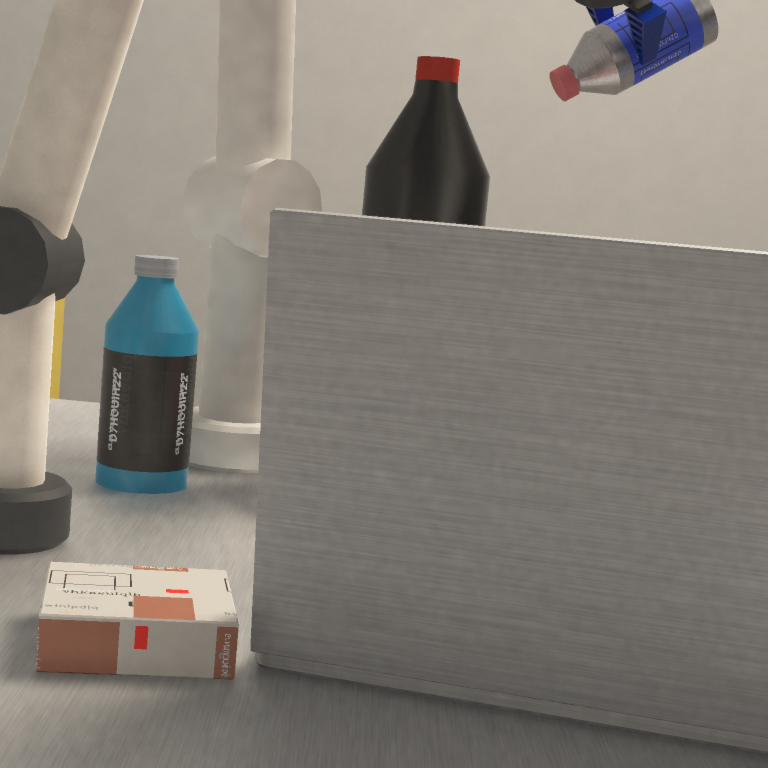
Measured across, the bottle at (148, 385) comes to 0.06m.
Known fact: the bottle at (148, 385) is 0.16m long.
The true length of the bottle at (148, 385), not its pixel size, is 0.16m.
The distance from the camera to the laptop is 0.58m.
